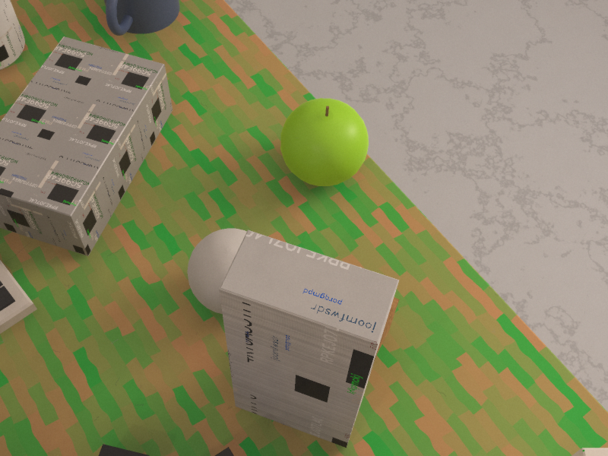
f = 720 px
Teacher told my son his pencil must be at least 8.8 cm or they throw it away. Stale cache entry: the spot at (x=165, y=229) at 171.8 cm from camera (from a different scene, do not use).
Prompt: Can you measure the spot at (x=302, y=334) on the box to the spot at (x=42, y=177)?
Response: Approx. 28.8 cm

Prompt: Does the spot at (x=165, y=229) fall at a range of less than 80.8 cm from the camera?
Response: Yes

